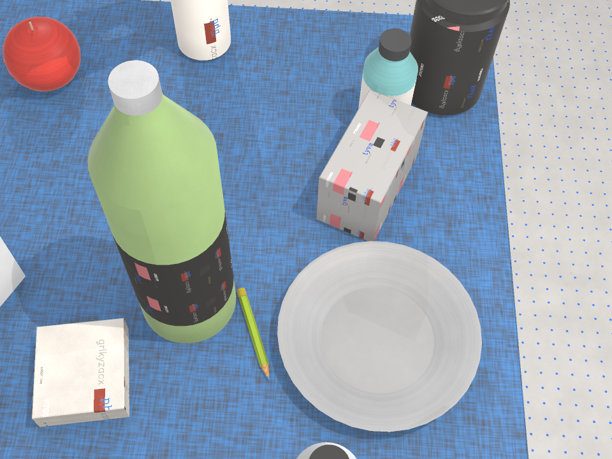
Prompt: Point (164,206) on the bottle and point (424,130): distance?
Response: Approximately 40.7 cm.

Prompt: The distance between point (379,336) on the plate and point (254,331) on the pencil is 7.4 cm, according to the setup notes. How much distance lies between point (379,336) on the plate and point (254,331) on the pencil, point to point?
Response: 7.4 cm

